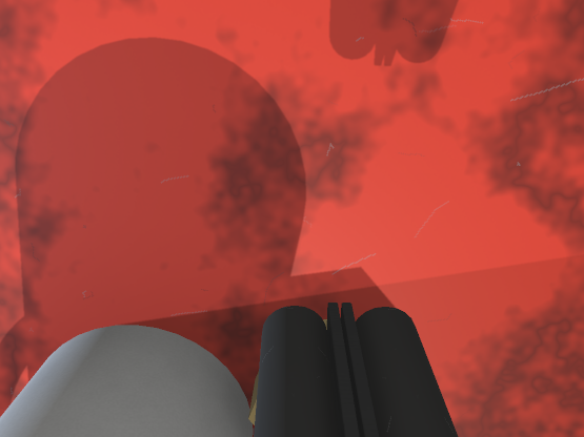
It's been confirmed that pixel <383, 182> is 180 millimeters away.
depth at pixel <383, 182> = 180 millimeters
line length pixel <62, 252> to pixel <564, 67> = 170 millimeters
